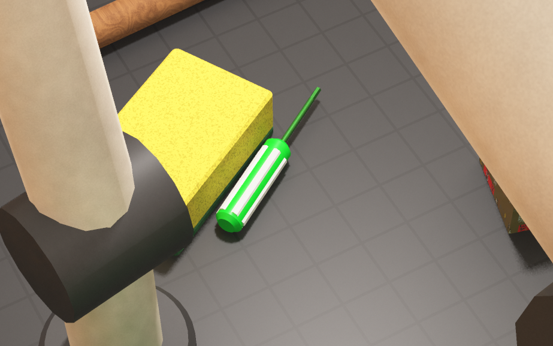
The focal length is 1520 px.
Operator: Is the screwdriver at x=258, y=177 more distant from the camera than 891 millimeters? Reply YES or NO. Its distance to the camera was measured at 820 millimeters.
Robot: NO
